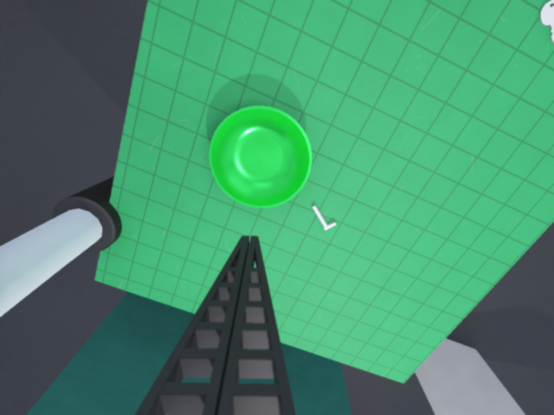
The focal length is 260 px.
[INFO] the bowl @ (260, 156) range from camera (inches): 13.8
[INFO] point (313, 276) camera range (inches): 16.8
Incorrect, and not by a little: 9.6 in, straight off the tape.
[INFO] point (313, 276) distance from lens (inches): 9.6
